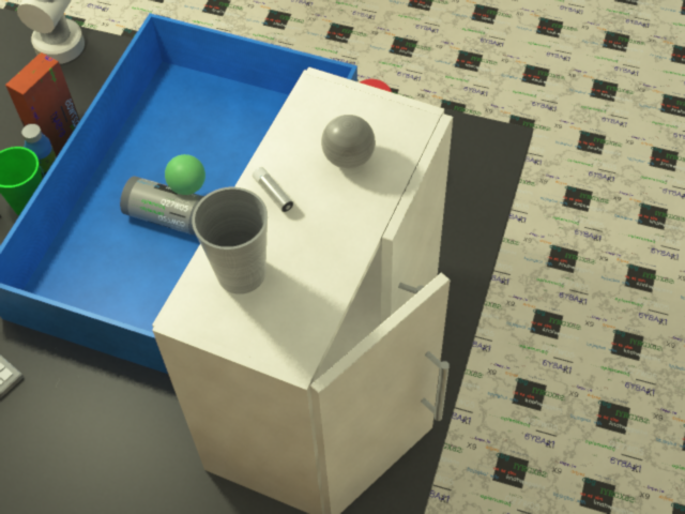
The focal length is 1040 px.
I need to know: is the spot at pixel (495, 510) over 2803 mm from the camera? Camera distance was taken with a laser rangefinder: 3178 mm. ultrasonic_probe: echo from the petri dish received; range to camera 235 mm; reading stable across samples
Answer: yep
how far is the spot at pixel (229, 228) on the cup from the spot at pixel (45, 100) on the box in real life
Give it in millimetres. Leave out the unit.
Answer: 973
